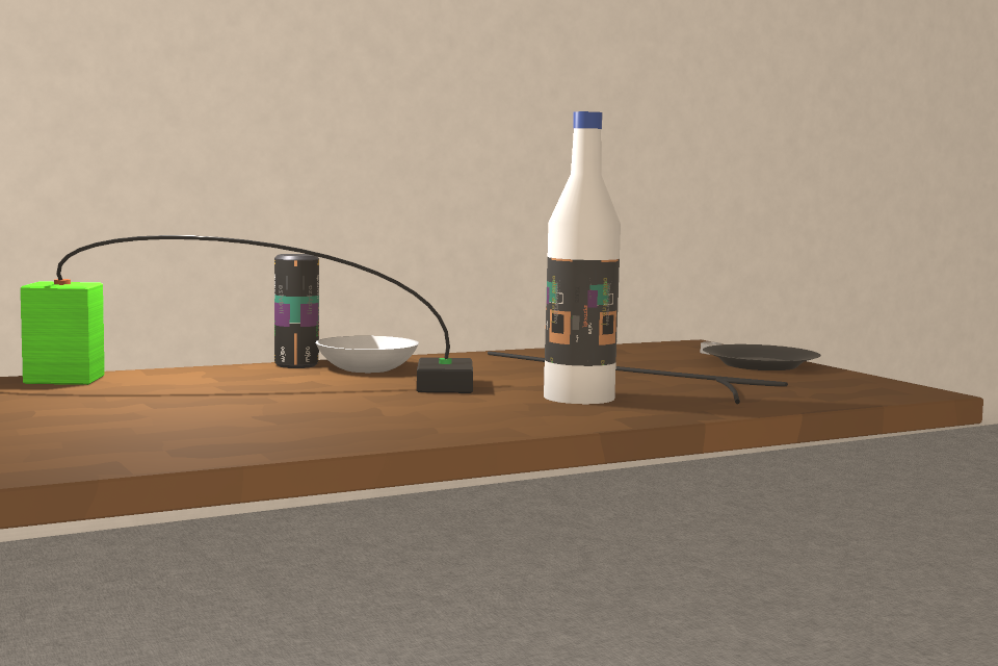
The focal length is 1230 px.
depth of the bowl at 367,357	4.7 ft
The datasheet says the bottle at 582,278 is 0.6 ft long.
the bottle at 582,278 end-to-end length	0.6 ft
